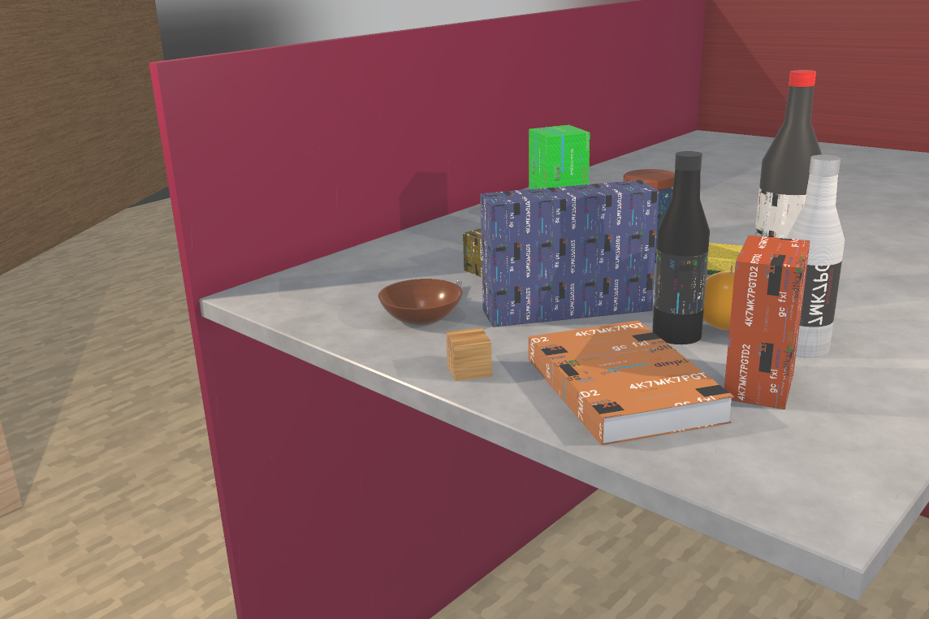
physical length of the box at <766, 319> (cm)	17.7
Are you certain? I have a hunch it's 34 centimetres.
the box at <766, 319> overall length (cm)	17.7
